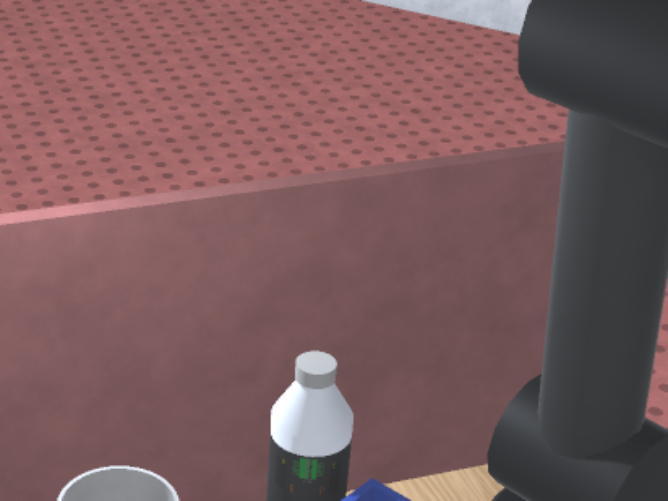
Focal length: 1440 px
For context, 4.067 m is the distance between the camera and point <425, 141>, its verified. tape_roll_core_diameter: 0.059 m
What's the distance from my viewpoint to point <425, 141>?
Point <425, 141> is at a depth of 4.067 m.

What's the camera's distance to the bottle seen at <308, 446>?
The depth of the bottle seen at <308, 446> is 1.22 m.

